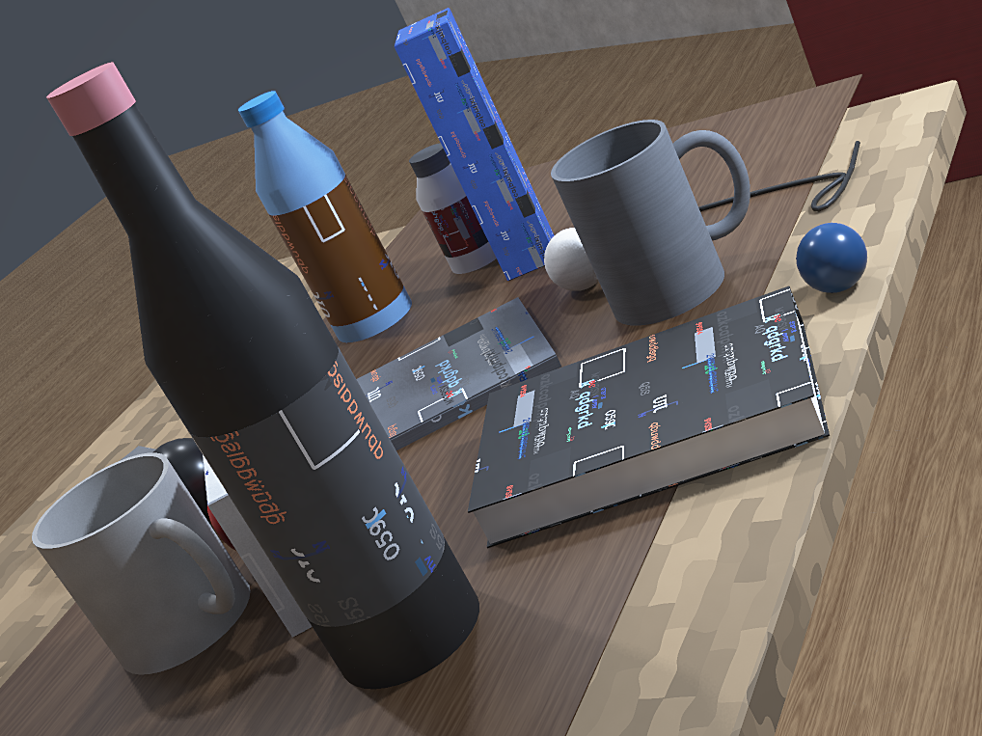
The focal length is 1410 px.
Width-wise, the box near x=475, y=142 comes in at 0.04 m.
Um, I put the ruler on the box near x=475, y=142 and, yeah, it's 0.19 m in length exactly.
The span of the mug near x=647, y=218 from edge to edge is 0.11 m.
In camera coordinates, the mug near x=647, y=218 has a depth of 0.83 m.
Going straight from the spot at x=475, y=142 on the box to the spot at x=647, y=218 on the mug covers 0.19 m.
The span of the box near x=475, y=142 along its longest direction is 0.19 m.
